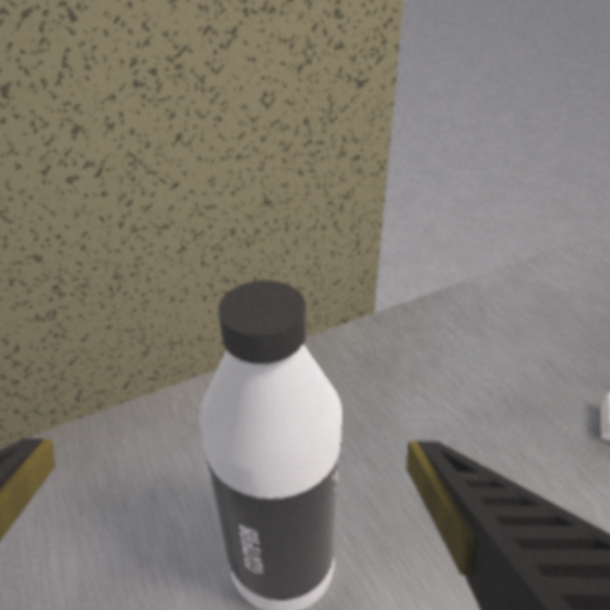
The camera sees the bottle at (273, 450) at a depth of 19 cm.
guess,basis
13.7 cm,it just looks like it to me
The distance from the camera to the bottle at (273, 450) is 19 cm.
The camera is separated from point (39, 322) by 69.7 cm.
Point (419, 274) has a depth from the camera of 168.1 cm.
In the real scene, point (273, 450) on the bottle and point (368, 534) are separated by 14.5 cm, point to point.
